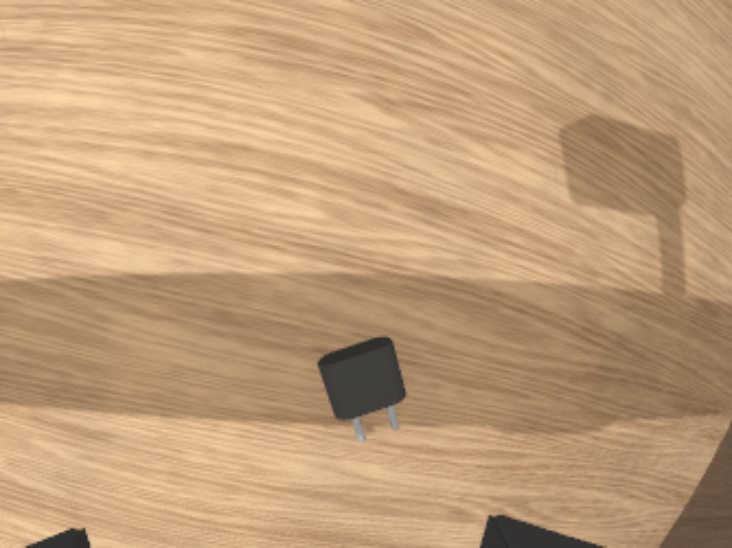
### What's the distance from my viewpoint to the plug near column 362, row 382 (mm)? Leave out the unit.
228

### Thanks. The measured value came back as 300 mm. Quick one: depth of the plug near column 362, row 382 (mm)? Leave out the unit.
300

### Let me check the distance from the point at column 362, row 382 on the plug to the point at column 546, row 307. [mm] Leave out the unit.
150

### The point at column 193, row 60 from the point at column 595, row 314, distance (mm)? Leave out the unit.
335

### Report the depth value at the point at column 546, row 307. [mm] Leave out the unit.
343

